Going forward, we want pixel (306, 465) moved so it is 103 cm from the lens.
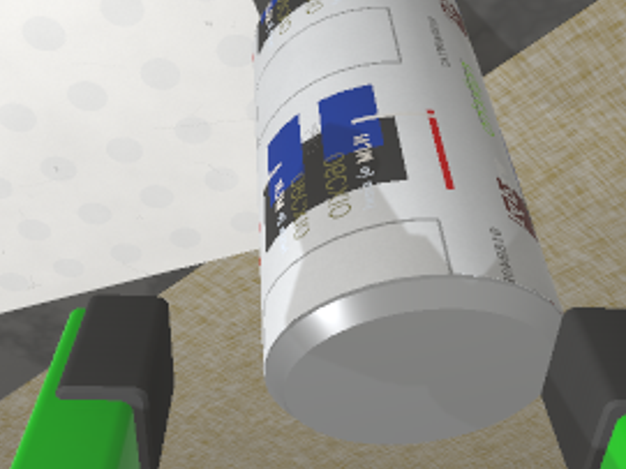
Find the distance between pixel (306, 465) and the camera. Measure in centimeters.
around 204 cm
